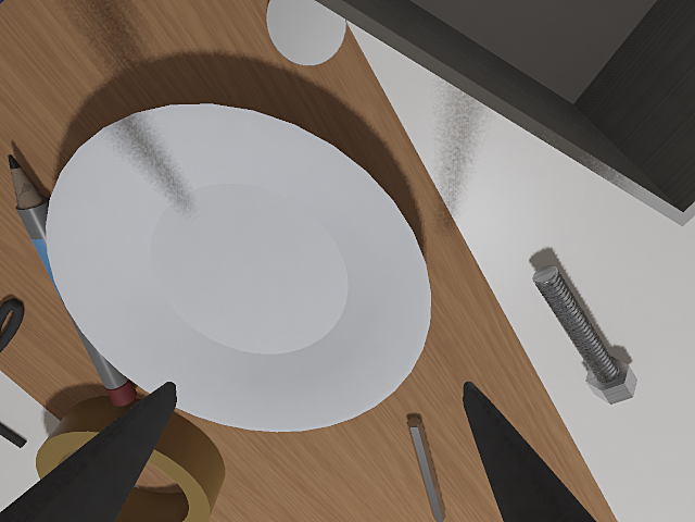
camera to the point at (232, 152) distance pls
16.7 cm

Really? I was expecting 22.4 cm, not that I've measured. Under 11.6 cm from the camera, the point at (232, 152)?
No

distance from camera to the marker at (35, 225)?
19.5 cm

